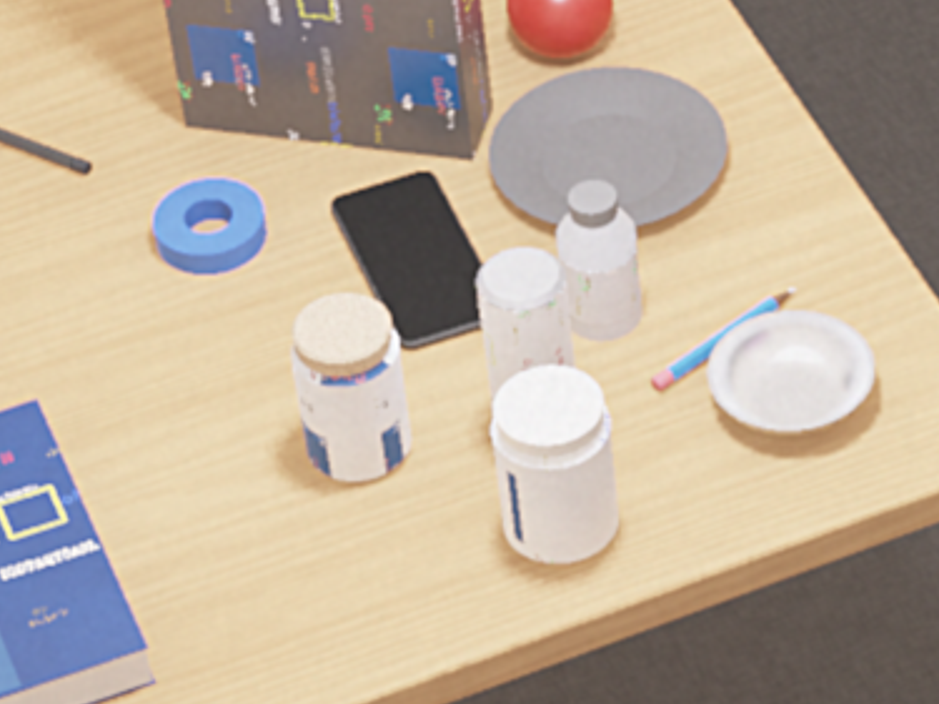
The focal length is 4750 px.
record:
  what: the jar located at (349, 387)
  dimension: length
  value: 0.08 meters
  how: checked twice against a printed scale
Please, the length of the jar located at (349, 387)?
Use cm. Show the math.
Actual size ~ 8.0 cm (from the question)
Answer: 8.0 cm
